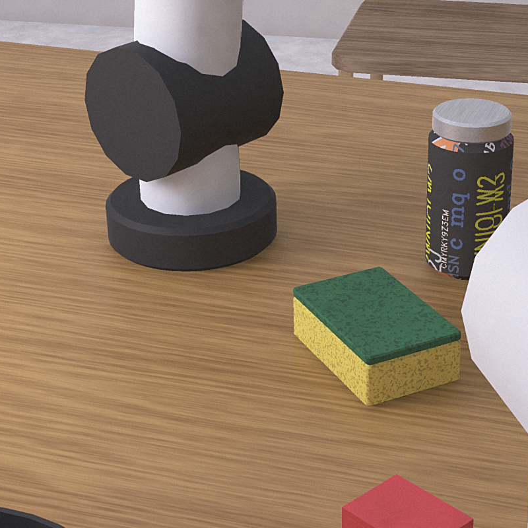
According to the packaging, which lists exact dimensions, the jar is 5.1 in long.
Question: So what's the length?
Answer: It's 5.1 in.

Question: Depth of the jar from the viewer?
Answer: Depth: 36.3 in.

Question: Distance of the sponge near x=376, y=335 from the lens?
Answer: Depth: 32.2 in.

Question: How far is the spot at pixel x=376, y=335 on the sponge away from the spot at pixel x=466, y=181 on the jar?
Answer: I get 6.3 in.

